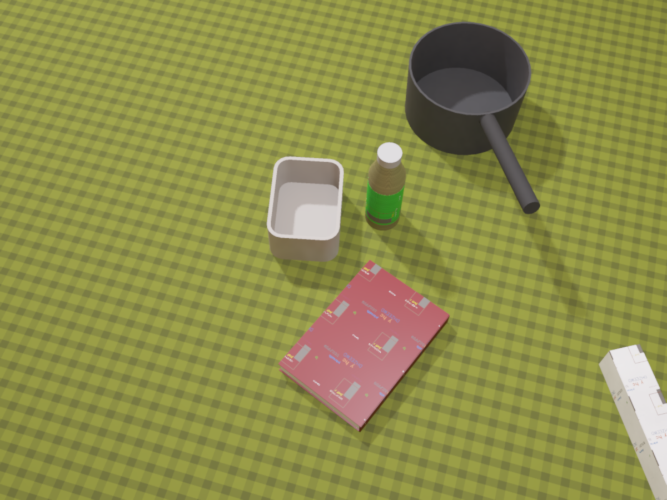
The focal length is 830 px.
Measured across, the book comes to 0.13 m.
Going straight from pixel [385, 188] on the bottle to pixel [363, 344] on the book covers 0.2 m.
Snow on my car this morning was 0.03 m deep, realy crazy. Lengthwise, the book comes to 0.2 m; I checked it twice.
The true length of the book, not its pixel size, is 0.2 m.
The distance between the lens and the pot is 1.34 m.
